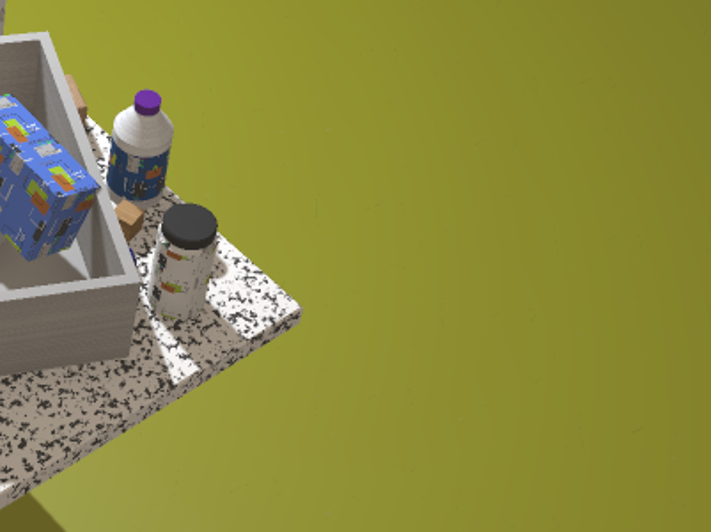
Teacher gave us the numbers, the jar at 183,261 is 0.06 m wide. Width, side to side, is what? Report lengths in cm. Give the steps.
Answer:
True size ~ 6.0 cm, as given
So the width is 6.0 cm.
